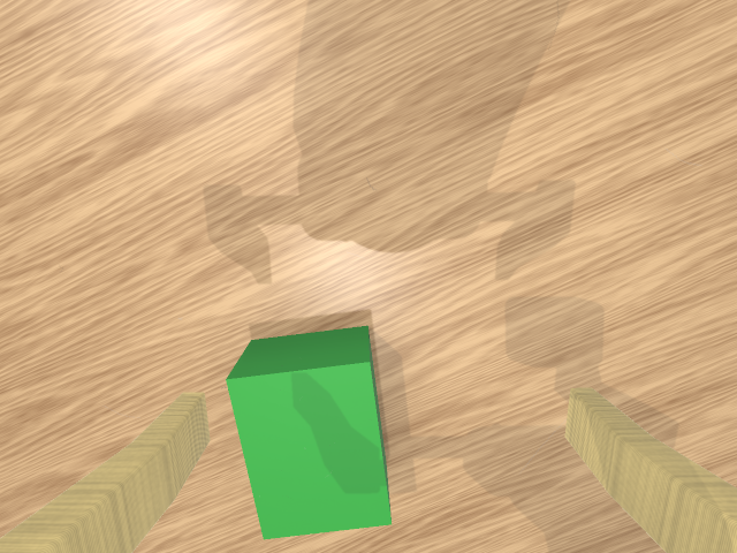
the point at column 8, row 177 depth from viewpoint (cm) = 17.7
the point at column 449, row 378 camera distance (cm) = 20.5
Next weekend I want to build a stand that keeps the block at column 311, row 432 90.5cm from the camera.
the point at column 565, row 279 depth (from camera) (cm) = 19.3
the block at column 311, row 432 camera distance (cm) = 16.7
